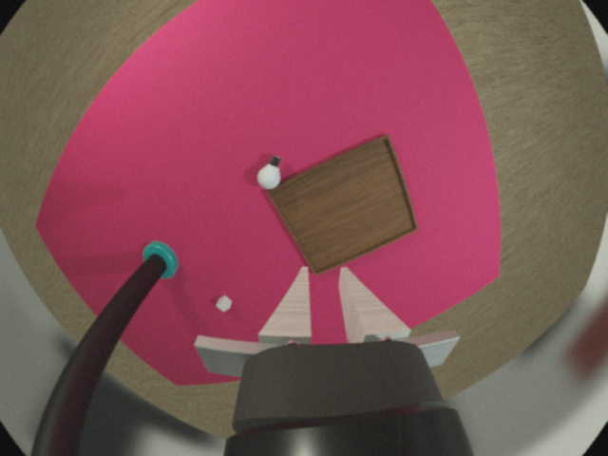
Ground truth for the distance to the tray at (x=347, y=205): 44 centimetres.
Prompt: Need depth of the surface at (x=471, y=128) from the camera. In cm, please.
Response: roughly 36.7 centimetres

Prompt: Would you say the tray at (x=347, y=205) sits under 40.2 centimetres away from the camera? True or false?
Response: false

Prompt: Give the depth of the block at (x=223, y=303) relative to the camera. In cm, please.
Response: roughly 51.8 centimetres

